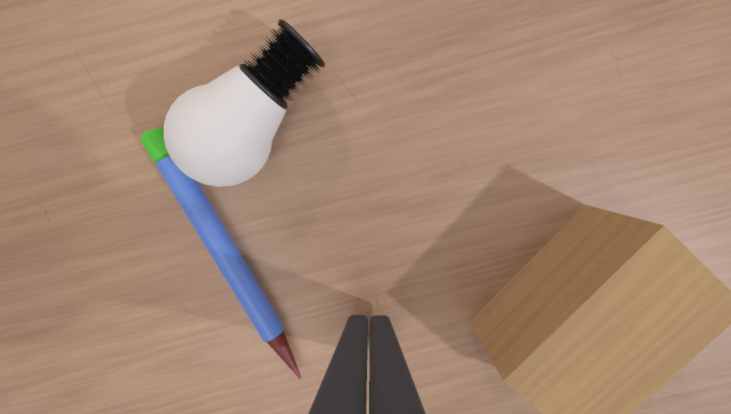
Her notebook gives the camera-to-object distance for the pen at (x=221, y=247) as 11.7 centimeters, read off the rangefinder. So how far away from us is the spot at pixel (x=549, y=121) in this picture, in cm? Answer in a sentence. The depth is 11.9cm.
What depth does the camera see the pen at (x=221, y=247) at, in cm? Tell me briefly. 11.7cm, going by the figure you gave.
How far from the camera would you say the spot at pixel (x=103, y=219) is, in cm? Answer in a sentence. The camera is 12.3cm from the spot at pixel (x=103, y=219).
